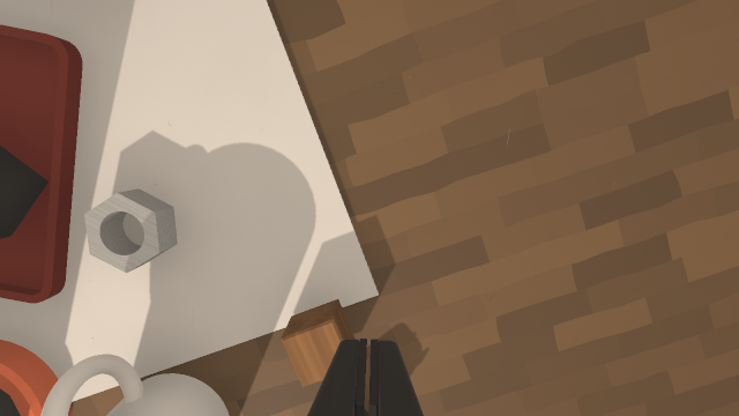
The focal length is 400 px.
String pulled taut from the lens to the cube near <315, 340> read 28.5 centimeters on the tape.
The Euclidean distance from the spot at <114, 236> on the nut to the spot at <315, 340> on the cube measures 17.2 centimeters.
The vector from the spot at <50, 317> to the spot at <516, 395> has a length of 39.1 centimeters.
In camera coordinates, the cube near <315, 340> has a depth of 28.5 centimeters.
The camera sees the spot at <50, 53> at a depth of 29.3 centimeters.
